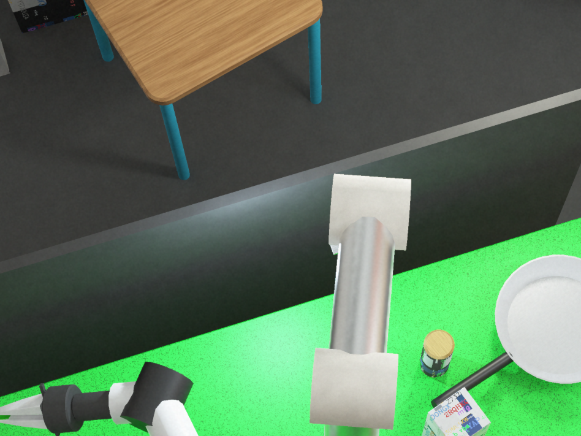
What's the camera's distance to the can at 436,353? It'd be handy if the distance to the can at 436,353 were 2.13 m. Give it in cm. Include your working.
Physical size ≈ 5.0 cm
Endpoints: (422, 349), (451, 357)
Size in pixels = sqrt((451 - 422)^2 + (357 - 349)^2) = 30 px
Focal length ≈ 1440 px
Depth = focal length * physical size / size in pixels = 1440 * 5.0 / 30 = 240.0 cm
